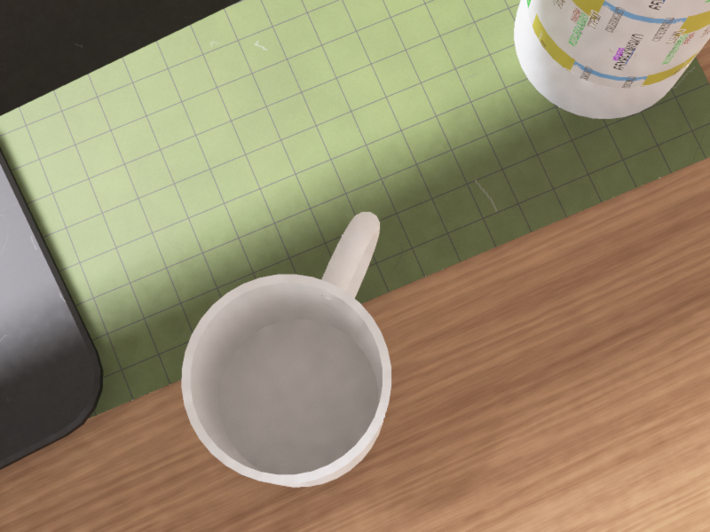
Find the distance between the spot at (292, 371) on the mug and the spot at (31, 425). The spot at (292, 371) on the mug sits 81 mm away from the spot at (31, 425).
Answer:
81 mm.
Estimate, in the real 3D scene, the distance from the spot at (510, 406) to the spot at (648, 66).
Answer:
Roughly 112 mm.
